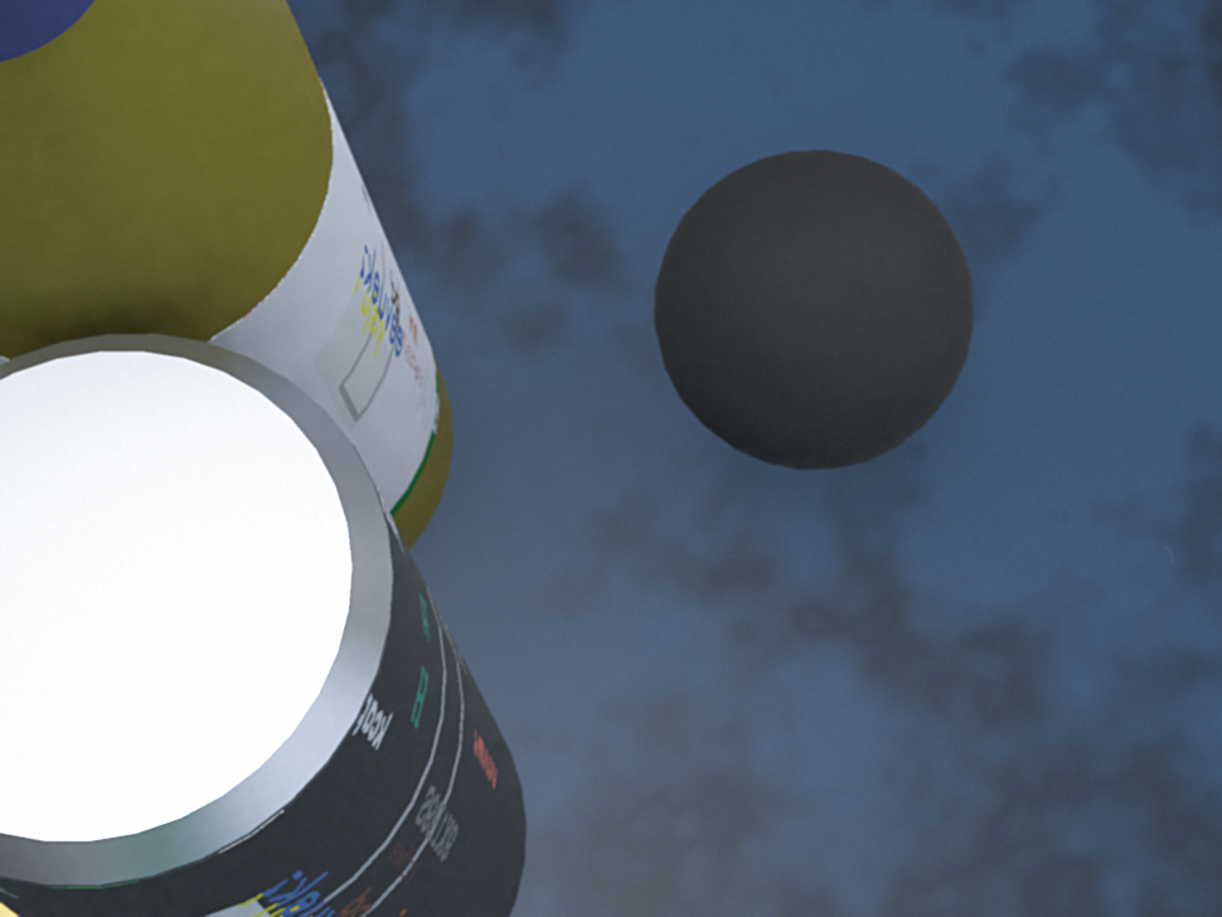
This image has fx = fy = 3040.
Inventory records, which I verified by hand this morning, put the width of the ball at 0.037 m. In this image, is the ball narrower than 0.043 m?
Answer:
Yes.
